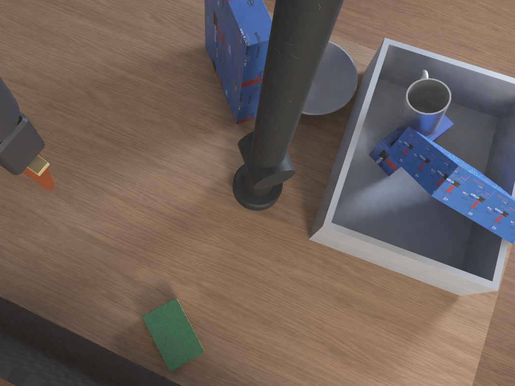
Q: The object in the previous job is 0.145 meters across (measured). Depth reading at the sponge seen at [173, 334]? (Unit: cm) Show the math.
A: Physical size: about 7.2 cm
Endpoints: (155, 343), (191, 325)
Size in the image = sqrt((191 - 155)^2 + (343 - 325)^2) = 40 px
Focal length: about 470 px
Depth = focal length * physical size / size in the image = 470 * 7.2 / 40 = 84.6 cm
